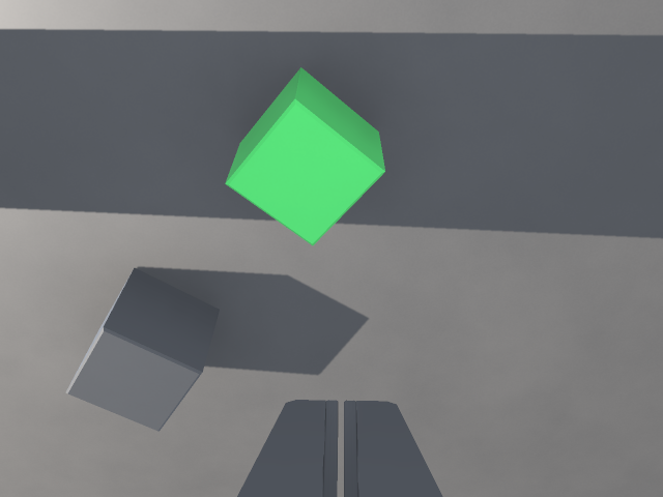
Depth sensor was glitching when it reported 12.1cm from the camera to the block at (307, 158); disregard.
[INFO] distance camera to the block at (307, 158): 18.9cm.
